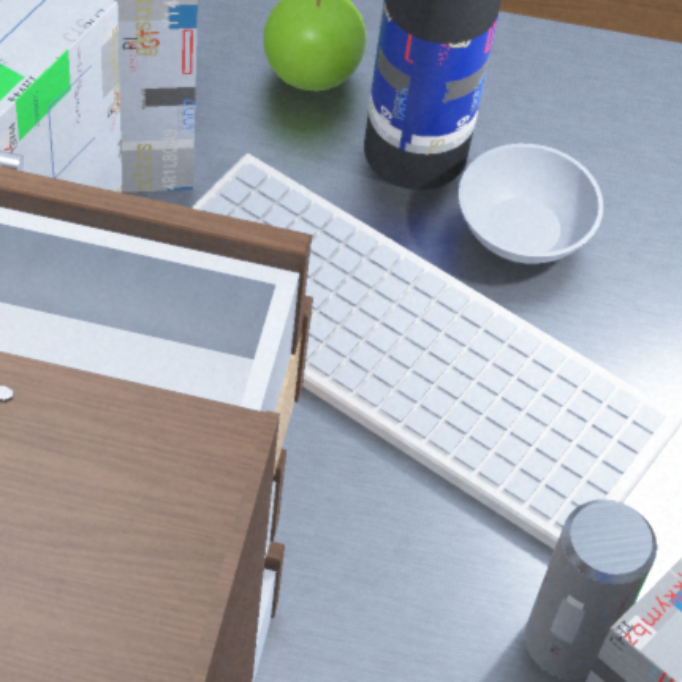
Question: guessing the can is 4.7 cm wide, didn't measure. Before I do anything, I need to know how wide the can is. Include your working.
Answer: Distance from the camera ≈ 103.8 cm
Edge pixels: (548, 569), (628, 608)
Span in pixels = √((628 - 548)² + (608 - 569)²) = 89 px
Focal length ≈ 1860 px
True span = distance from the camera × span in pixels / focal length = 103.8 × 89 / 1860 = 5.0 cm
